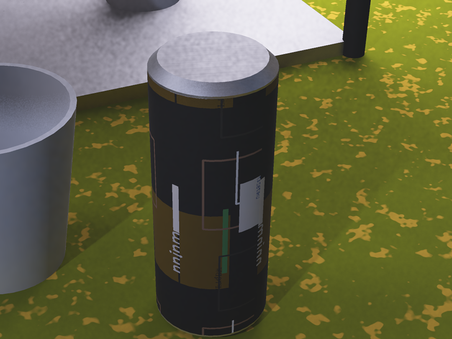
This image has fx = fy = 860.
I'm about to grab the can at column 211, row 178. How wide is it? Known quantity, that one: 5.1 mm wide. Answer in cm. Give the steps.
5.1 mm can't be right, so I'll go by the picture.
Distance from the camera ≈ 36.8 cm
Edge pixels: (151, 184), (272, 184)
Size in the image = 272 - 151 = 121 px
Real size = distance from the camera * size in the image / focal length = 36.8 * 121 / 860 = 5.2 cm
